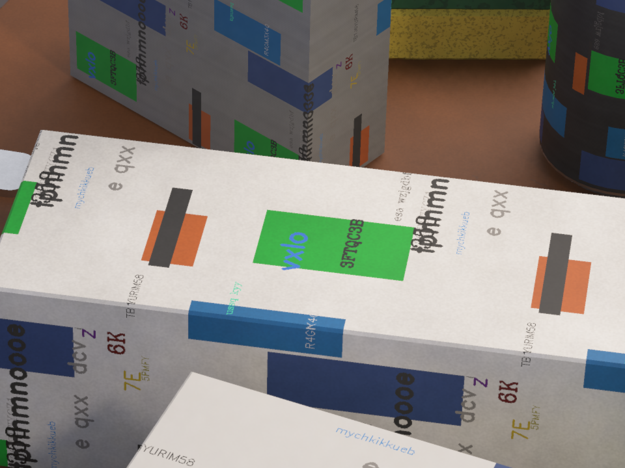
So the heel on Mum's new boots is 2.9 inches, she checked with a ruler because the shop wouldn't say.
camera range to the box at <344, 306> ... 32 inches
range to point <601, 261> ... 32.6 inches
